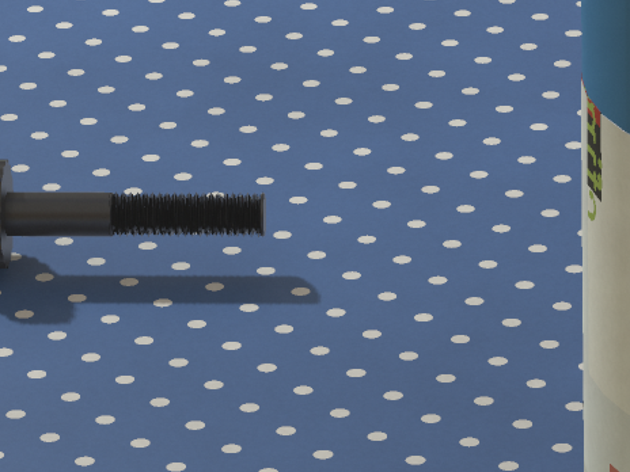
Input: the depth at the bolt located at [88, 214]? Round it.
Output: 0.7 metres
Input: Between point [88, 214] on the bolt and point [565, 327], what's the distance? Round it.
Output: 0.06 metres
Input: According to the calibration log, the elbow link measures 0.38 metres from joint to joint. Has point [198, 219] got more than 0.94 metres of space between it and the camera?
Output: no
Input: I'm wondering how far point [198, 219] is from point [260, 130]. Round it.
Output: 0.05 metres
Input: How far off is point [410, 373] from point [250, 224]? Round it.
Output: 0.04 metres
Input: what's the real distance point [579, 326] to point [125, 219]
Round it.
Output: 0.06 metres
